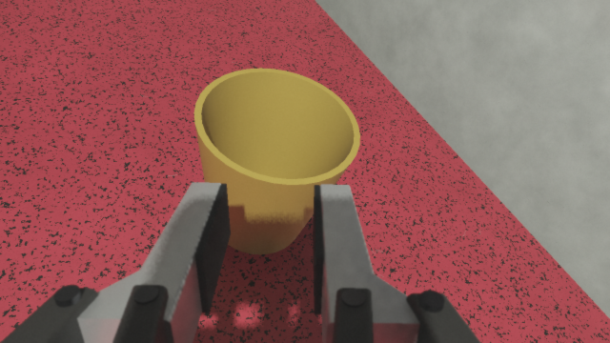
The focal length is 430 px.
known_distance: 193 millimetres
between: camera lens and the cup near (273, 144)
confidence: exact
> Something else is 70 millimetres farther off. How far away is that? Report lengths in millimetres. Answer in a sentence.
It works out to 263 millimetres.
